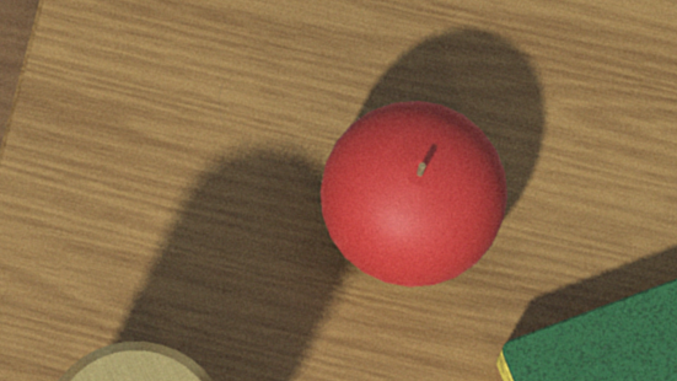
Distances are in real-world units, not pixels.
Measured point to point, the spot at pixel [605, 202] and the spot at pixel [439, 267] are 9 centimeters apart.
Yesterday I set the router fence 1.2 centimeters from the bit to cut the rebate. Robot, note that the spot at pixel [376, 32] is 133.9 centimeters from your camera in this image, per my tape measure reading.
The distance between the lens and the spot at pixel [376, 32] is 133.9 centimeters.
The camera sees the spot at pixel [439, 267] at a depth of 127.1 centimeters.
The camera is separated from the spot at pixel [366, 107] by 133.2 centimeters.
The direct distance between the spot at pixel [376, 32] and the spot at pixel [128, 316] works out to 14.9 centimeters.
